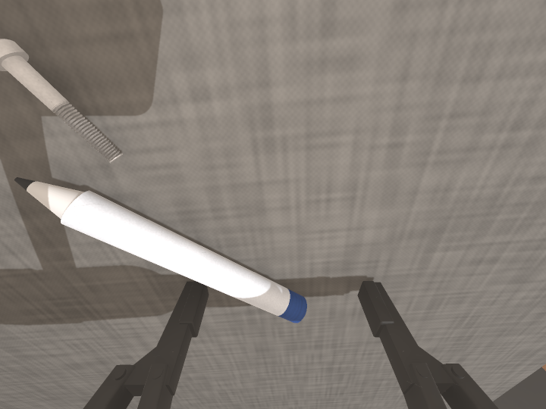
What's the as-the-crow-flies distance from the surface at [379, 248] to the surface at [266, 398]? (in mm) 242 mm
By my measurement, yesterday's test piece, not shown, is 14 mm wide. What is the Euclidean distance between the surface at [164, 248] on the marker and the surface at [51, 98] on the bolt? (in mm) 64 mm
